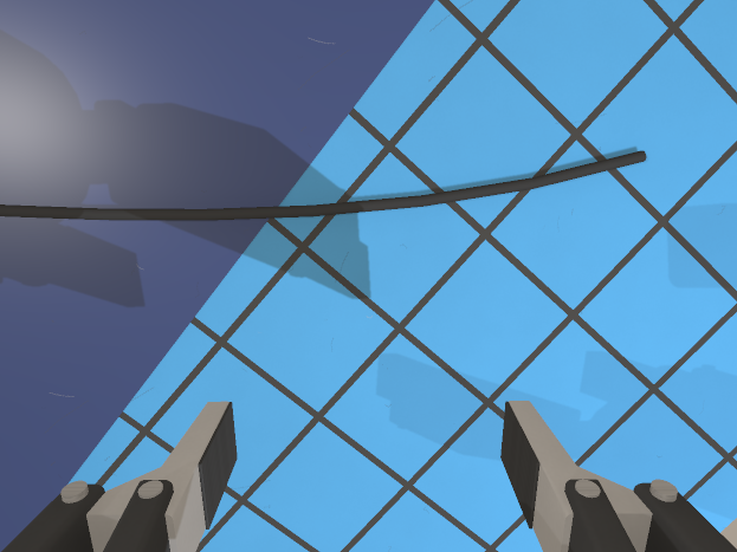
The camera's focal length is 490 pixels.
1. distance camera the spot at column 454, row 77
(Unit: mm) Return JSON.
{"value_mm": 184}
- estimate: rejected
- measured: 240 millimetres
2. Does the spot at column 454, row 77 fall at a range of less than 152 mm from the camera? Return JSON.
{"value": false}
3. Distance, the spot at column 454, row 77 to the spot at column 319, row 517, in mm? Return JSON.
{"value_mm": 253}
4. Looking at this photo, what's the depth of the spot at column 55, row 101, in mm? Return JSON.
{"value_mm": 233}
